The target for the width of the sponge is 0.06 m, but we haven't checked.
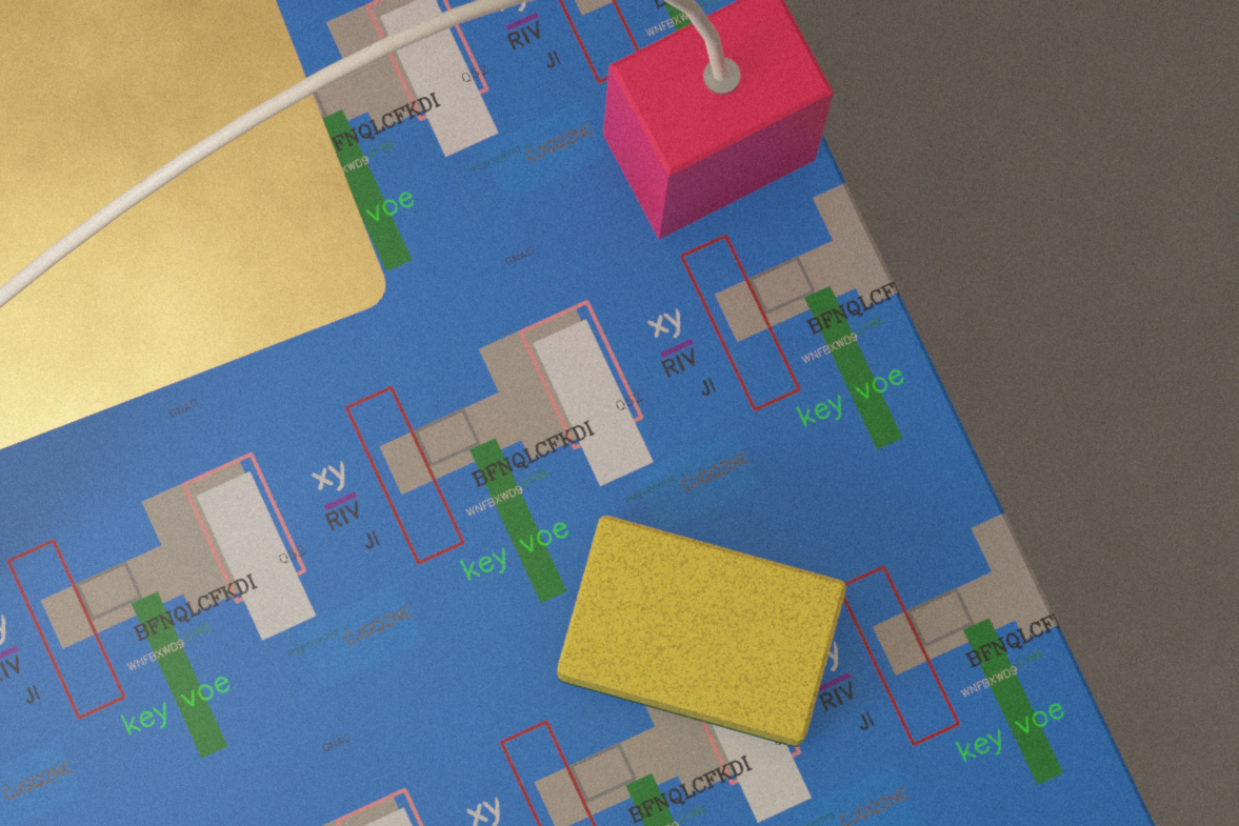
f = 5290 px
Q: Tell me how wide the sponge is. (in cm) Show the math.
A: Depth ~ 229.0 cm
Endpoints: (678, 715), (724, 548)
Size in the image = sqrt((724 - 678)**2 + (715 - 548)**2) = 173 px
Real size = depth * size in the image / focal length = 229.0 * 173 / 5290 = 7.5 cm
